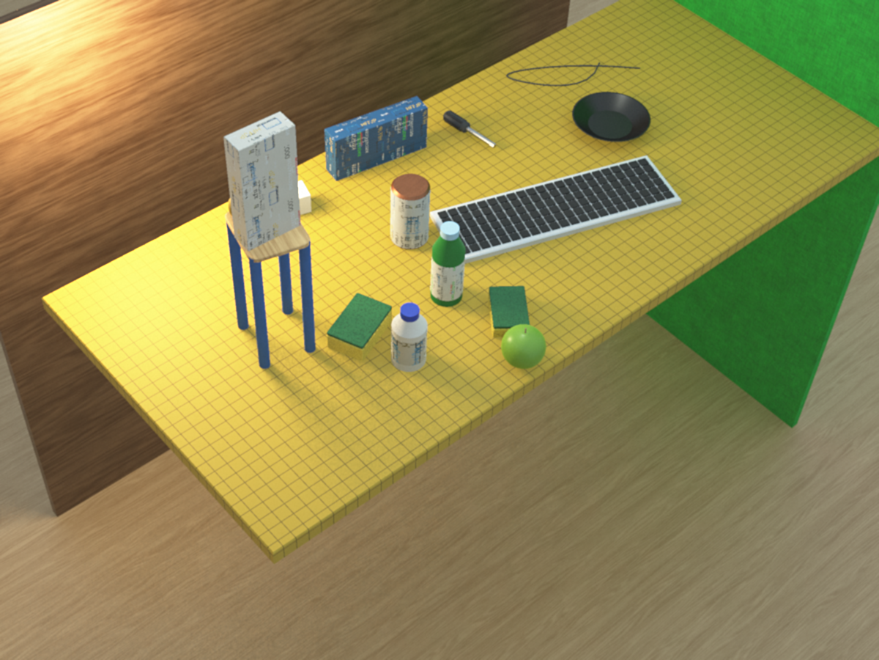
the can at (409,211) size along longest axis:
13 centimetres.
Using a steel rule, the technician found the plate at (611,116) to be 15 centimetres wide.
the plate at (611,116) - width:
15 centimetres.
